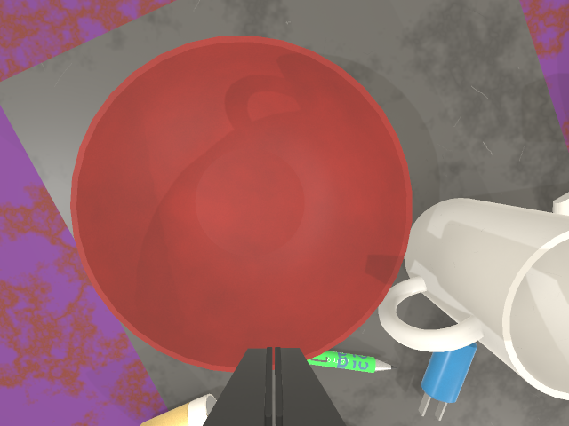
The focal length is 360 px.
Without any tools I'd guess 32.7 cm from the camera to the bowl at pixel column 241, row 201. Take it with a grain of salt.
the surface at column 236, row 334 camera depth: 21.4 cm.
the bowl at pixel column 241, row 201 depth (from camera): 23.6 cm.
